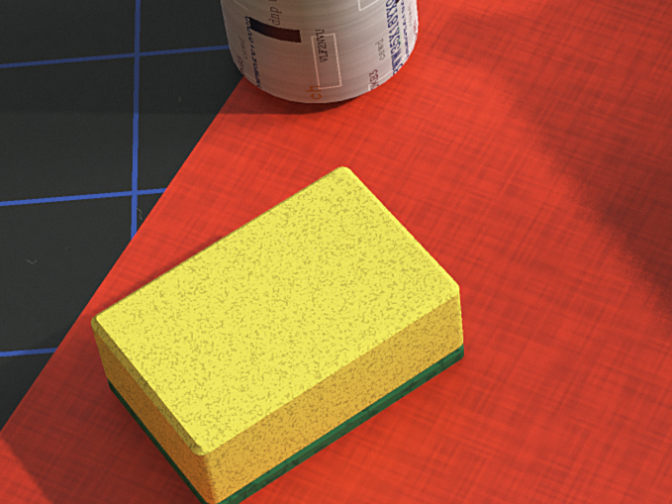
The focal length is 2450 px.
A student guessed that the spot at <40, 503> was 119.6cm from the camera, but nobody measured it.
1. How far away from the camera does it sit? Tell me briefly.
72.7cm from the camera.
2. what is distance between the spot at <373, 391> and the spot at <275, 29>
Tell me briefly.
12.6cm or so.
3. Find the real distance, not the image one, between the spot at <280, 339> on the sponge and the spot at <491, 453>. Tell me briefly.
Somewhere around 7.2cm.
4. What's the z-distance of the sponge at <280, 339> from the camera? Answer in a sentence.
The camera is 70.9cm from the sponge at <280, 339>.
